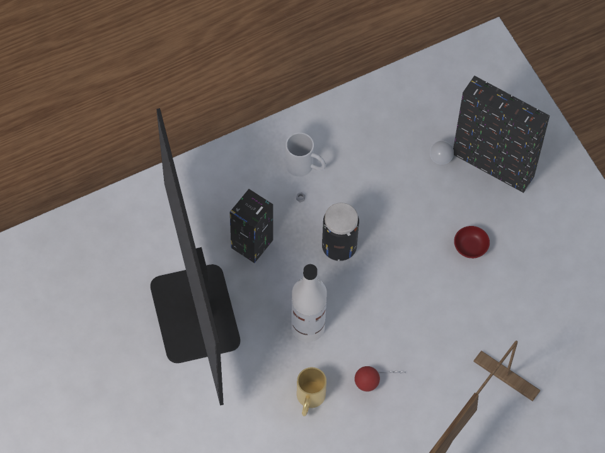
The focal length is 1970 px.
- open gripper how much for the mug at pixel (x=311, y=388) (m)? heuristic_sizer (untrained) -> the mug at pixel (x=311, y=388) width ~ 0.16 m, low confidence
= 0.06
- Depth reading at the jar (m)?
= 4.41
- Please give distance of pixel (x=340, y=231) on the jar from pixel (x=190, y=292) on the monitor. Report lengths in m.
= 0.38
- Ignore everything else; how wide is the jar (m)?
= 0.08
